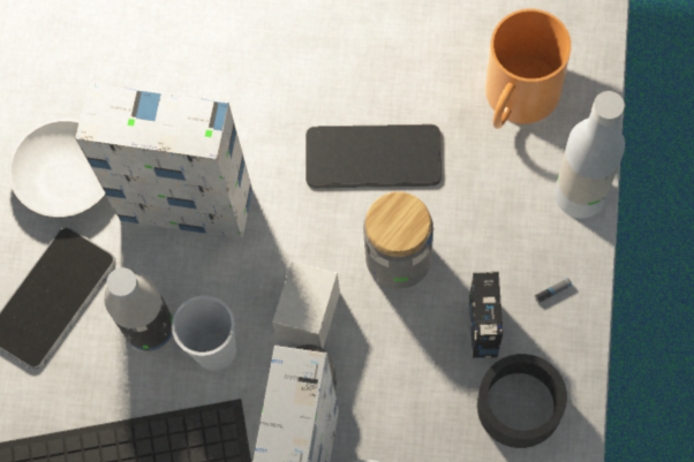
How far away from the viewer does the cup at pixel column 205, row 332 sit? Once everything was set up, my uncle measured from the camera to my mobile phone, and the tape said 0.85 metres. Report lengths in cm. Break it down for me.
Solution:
Actual span: about 7.9 cm
Edges: (182, 304), (234, 356)
Apparent span = sqrt((234 - 182)^2 + (356 - 304)^2) = 74 px
Focal length: about 1380 px
Depth = focal length * actual span / apparent span = 1380 * 7.9 / 74 = 147.3 cm
